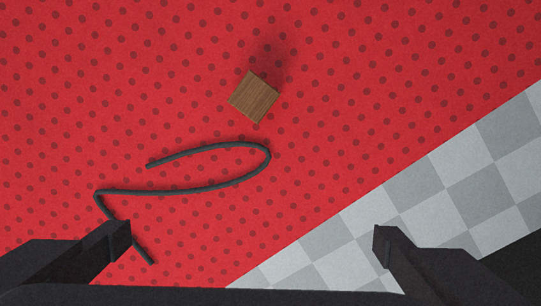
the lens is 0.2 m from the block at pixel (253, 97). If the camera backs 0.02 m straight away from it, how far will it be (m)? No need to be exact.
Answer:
It works out to 0.22 m.
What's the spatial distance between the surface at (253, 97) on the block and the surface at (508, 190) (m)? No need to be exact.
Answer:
0.23 m
